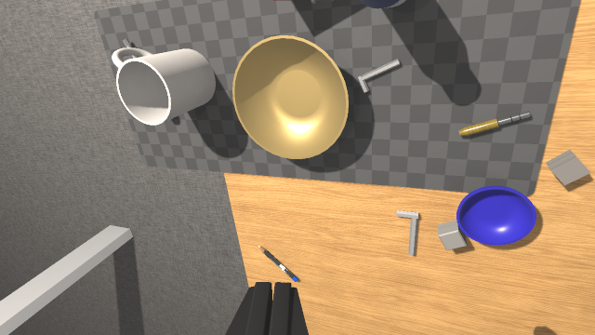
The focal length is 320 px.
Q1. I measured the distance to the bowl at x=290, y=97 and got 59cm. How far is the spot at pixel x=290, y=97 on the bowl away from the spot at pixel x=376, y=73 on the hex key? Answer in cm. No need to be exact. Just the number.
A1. 16

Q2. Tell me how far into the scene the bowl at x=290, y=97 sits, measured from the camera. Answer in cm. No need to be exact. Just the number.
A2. 59

